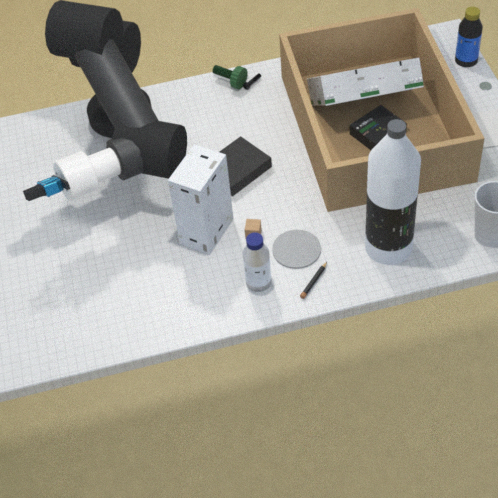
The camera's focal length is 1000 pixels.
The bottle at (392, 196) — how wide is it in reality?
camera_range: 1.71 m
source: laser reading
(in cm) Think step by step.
Distance = 171.0 cm (your figure)
Edges: (367, 190), (417, 194)
Apparent size = sqrt((417 - 367)^2 + (194 - 190)^2) = 50 px
True size = distance * apparent size / focal length = 171.0 * 50 / 1000 = 8.6 cm
